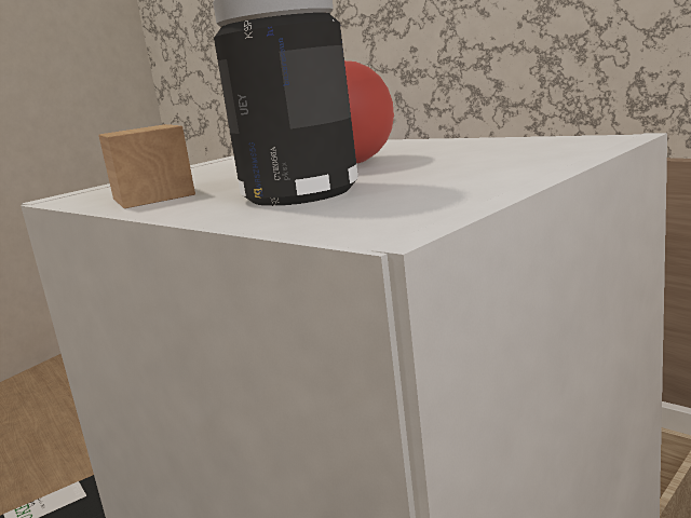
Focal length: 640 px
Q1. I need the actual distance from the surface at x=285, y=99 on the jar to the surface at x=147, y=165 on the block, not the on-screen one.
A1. 12.4 centimetres

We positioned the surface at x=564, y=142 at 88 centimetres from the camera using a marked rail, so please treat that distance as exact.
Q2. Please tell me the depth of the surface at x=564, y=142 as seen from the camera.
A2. 88 centimetres

